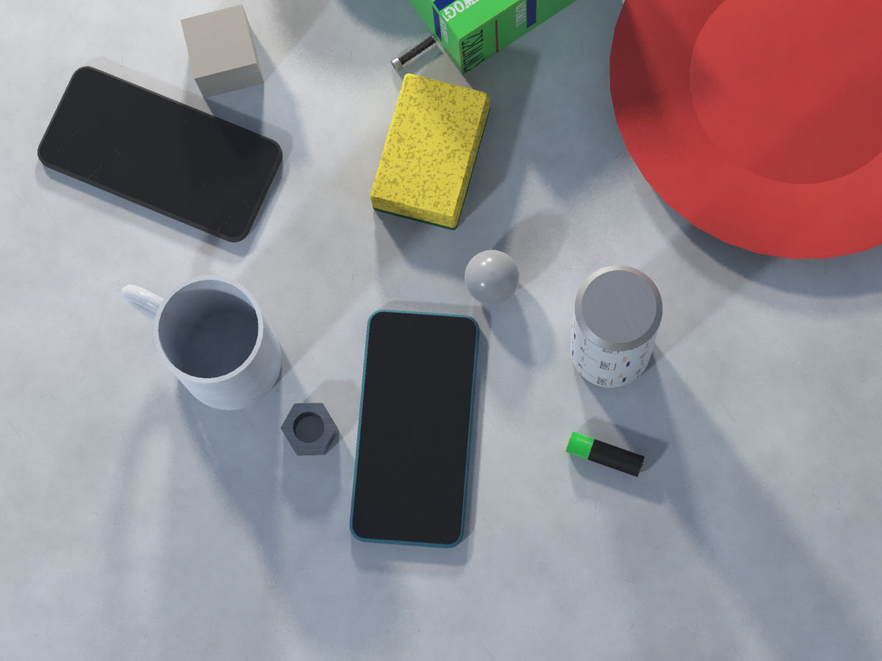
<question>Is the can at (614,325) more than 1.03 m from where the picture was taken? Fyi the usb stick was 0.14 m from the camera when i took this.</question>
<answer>yes</answer>
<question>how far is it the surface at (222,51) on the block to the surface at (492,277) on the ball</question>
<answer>approx. 0.24 m</answer>
